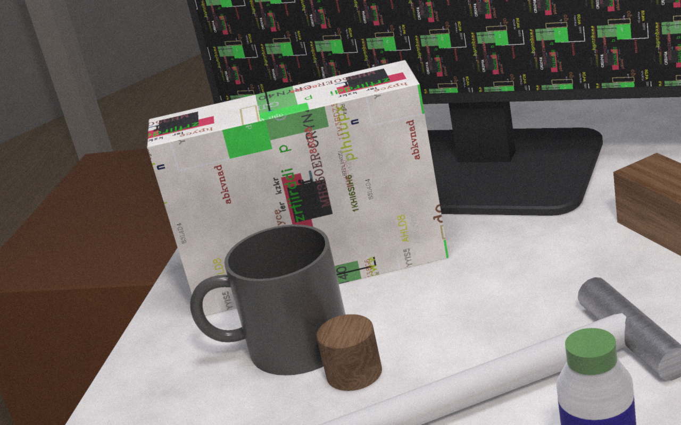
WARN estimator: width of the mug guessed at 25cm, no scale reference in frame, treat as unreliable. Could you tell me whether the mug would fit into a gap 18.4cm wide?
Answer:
yes
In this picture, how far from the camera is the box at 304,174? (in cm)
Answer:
I'd estimate 89.8cm.
